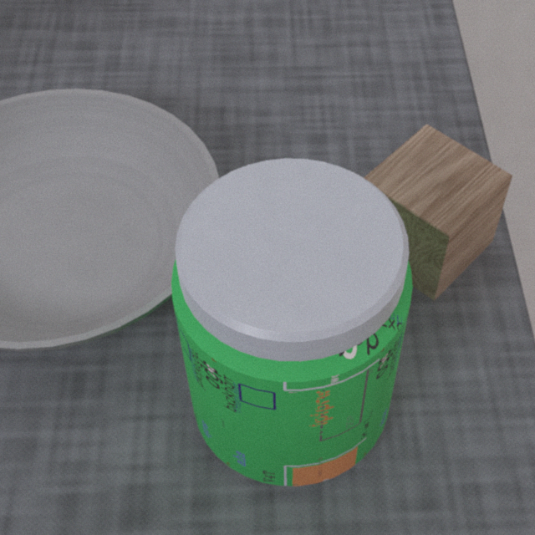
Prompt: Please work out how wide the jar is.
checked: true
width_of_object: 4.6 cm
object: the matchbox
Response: 7.3 cm.

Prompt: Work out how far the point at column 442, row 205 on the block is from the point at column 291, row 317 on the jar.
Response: 12.9 cm.

